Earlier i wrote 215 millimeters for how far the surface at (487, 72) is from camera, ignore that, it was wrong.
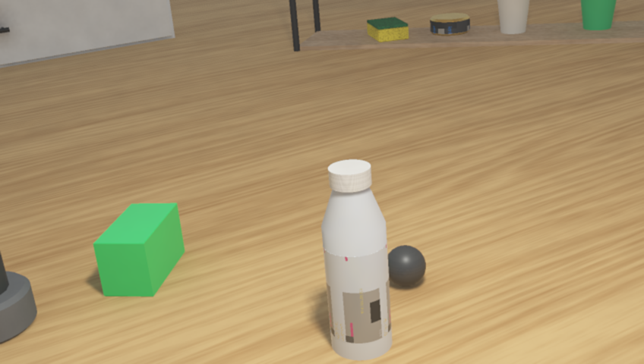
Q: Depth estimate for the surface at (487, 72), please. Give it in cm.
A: 132.9 cm
